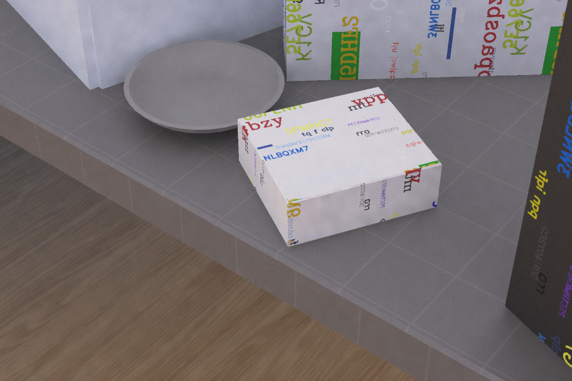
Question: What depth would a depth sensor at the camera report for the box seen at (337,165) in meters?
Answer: 0.483

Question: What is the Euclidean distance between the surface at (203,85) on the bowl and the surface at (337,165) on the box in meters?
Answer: 0.131

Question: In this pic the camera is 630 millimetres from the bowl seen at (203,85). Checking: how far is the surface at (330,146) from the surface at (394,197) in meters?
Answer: 0.044

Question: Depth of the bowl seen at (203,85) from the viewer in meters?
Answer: 0.63

